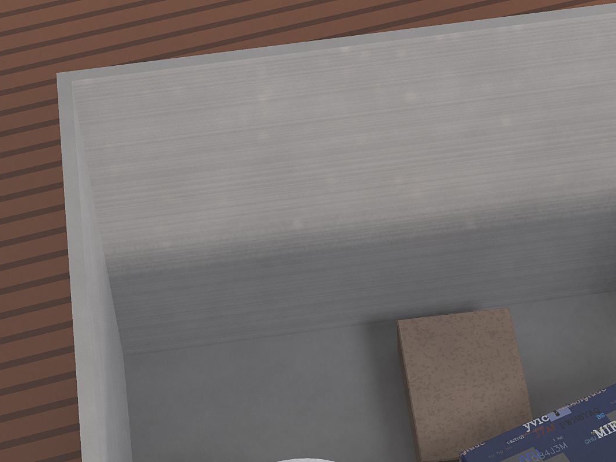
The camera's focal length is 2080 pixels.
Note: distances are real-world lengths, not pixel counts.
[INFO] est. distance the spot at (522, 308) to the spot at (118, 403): 26 cm
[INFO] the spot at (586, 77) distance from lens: 108.1 cm
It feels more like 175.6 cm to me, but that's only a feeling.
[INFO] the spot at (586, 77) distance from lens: 108.1 cm
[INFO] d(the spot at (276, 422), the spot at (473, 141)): 19.4 cm
